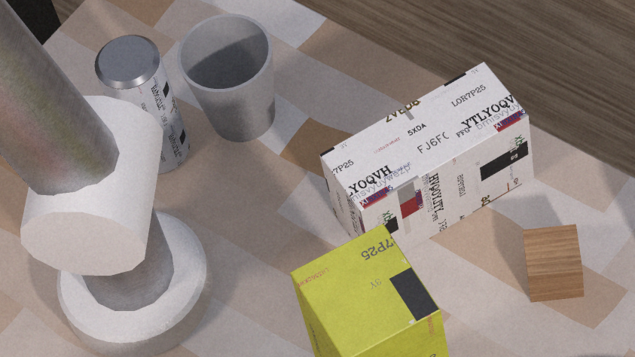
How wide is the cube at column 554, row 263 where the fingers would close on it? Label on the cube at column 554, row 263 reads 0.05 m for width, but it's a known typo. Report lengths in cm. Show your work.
Distance from the camera ≈ 150.4 cm
Opposite edges: (526, 266), (580, 260)
Size in pixels = √((580 − 526)² + (266 − 260)²) = 54 px
Focal length ≈ 1970 px
True size = distance from the camera × size in pixels ÷ focal length = 150.4 × 54 ÷ 1970 = 4.1 cm
